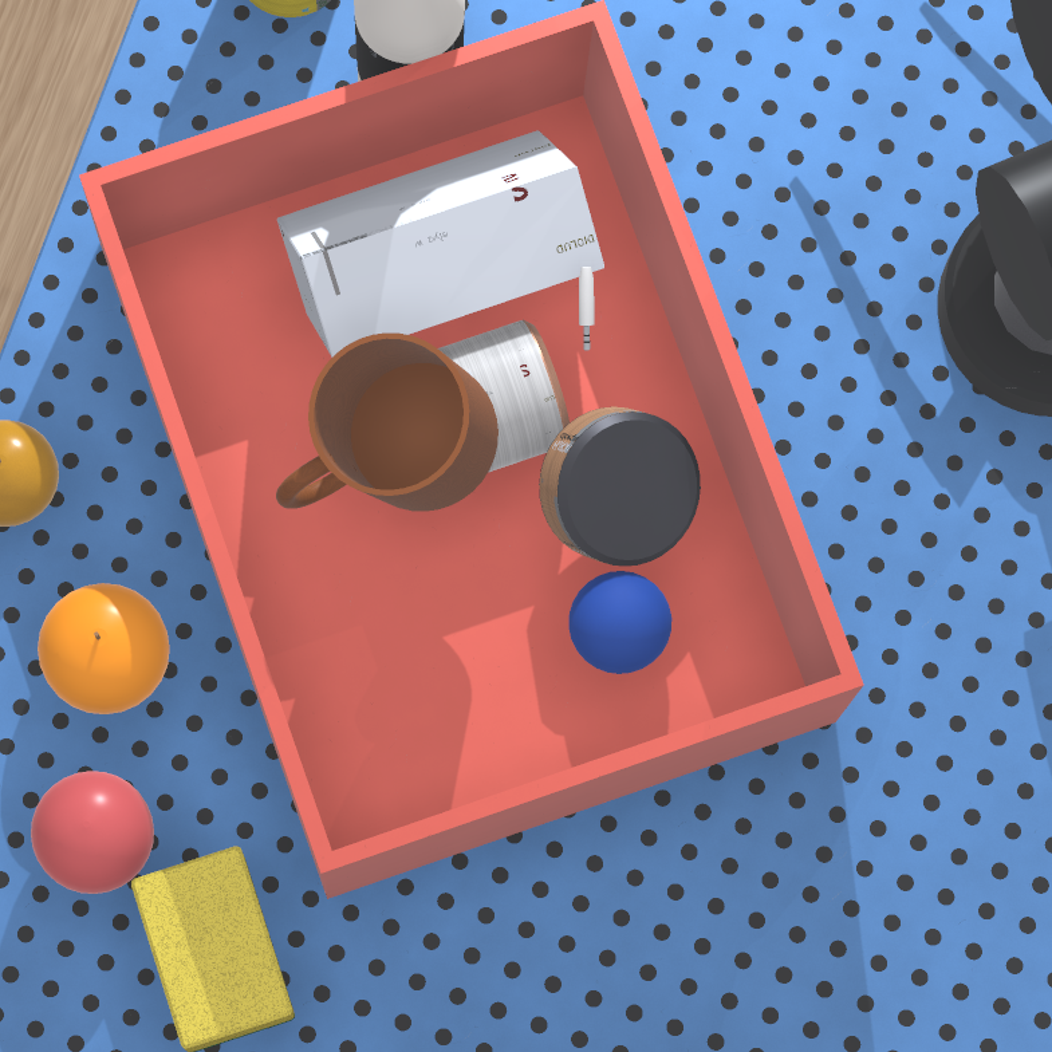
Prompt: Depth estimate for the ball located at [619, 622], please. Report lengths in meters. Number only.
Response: 1.81

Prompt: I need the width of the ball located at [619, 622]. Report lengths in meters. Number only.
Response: 0.06

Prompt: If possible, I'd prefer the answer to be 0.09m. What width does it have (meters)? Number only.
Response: 0.06

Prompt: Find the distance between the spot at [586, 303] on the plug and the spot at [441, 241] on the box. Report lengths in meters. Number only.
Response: 0.09

